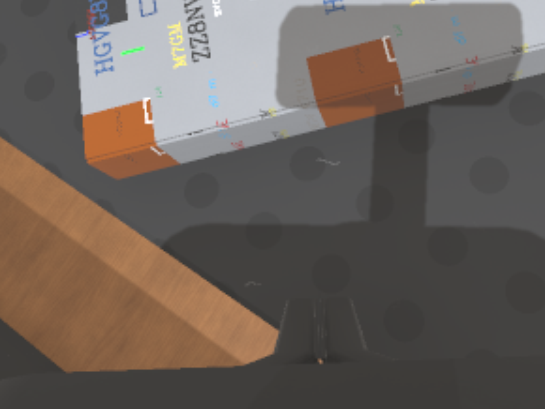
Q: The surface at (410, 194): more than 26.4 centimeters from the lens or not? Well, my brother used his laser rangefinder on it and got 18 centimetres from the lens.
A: No
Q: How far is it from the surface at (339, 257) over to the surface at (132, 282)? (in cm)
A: 101.8 centimeters
